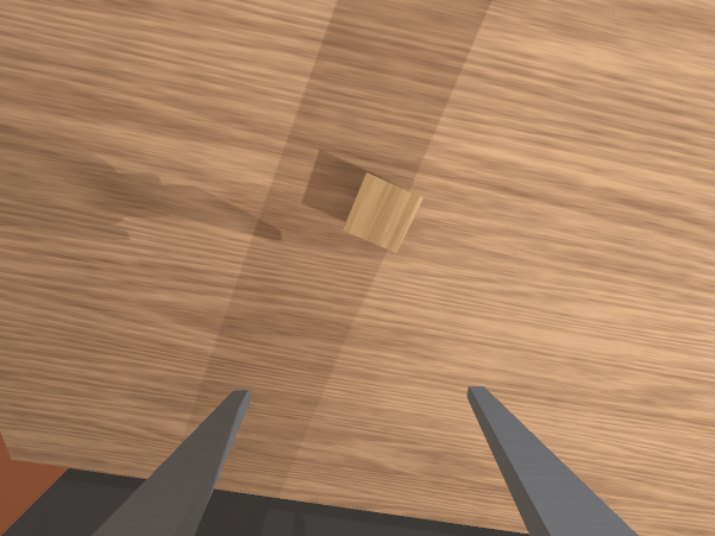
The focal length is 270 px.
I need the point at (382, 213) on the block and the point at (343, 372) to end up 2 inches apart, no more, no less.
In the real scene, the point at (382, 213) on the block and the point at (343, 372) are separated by 7 inches, point to point.
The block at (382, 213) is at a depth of 7 inches.
